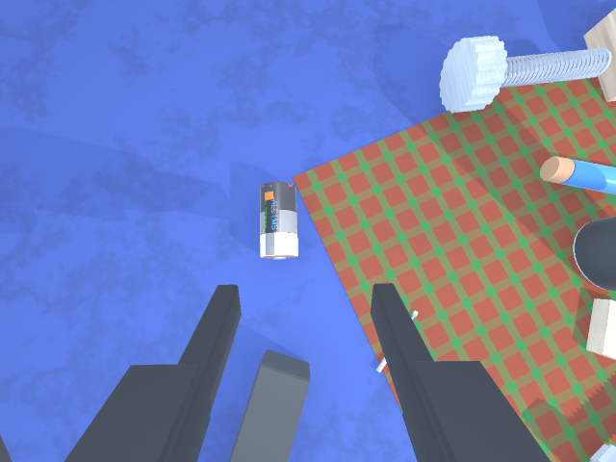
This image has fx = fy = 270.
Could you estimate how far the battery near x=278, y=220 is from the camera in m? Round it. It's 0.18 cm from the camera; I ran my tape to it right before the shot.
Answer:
I think there's been a mix-up: it looks like 0.18 m, not 0.18 cm.
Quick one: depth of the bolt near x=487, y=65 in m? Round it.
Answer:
0.18 m
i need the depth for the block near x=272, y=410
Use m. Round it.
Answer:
0.15 m
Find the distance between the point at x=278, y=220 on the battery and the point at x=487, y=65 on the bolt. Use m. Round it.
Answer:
0.17 m
